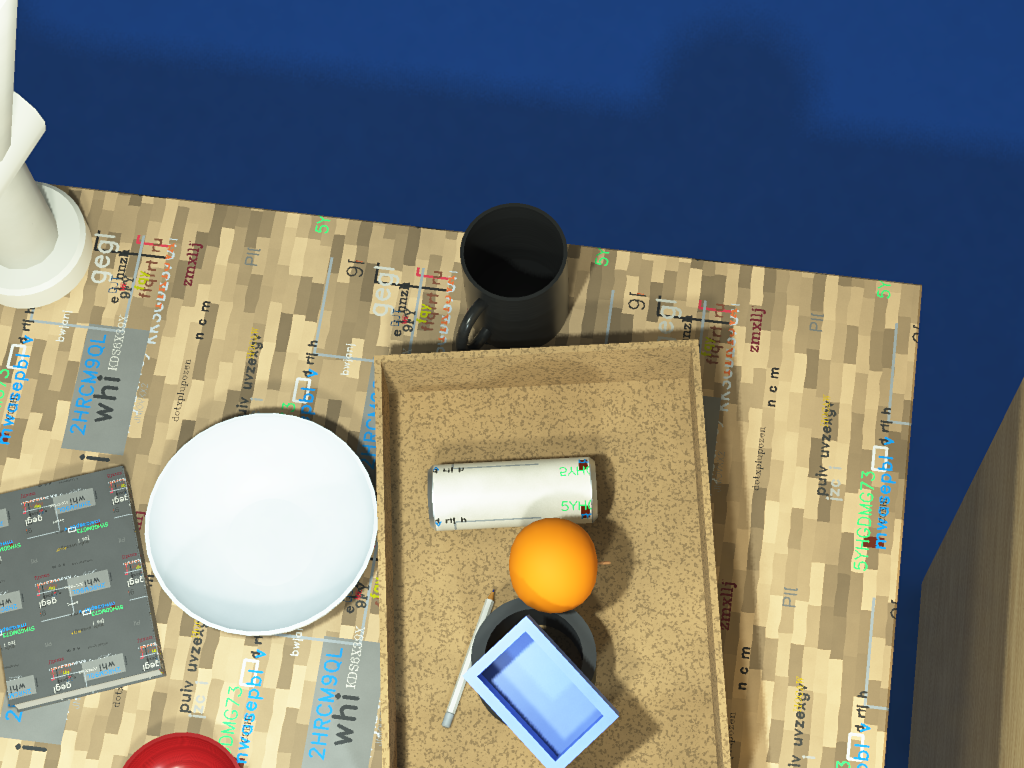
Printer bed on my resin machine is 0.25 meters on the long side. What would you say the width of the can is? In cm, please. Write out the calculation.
Distance ≈ 177.3 cm
Endpoints: (510, 461), (513, 526)
Size in pixels = √((513 - 510)² + (526 - 461)²) = 65 px
Focal length ≈ 2230 px
Physical size = distance · size in pixels / focal length = 177.3 · 65 / 2230 = 5.2 cm
